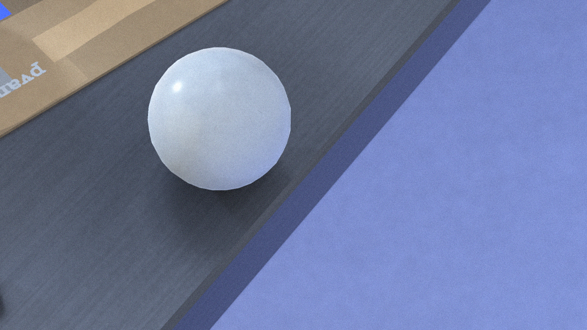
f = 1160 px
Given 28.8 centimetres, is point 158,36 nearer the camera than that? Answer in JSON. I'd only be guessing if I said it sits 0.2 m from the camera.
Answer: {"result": false}
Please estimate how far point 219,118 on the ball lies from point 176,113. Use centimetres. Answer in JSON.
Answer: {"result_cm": 1.3}
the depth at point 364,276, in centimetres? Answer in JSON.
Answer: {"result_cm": 120.5}
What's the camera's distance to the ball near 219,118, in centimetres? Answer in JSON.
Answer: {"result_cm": 32.5}
